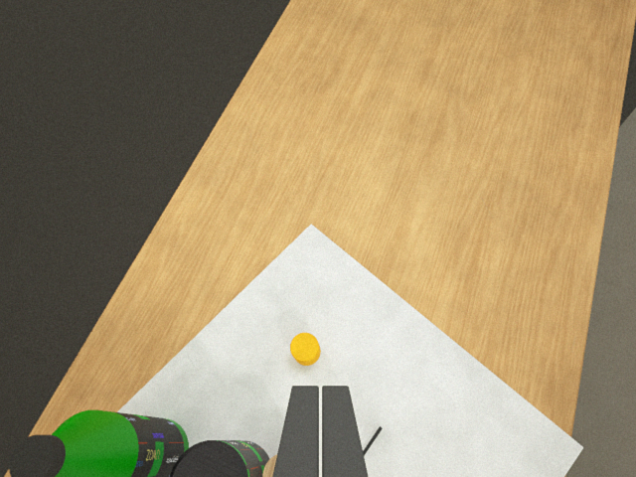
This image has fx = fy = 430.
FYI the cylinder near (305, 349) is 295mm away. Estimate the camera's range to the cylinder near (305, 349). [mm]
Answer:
295mm
